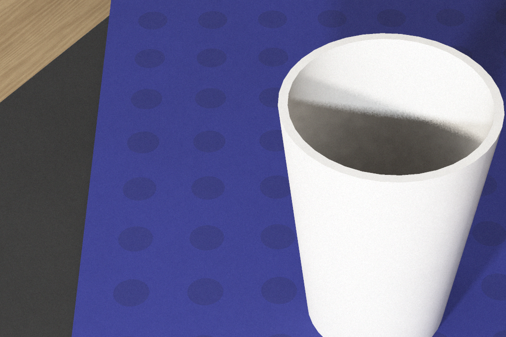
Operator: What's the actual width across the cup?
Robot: Close to 63 mm.
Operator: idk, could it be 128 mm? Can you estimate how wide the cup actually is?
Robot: The cup: about 63 mm.
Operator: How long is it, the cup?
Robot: Maybe 109 mm.
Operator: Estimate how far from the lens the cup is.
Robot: Roughly 400 mm from the viewpoint.
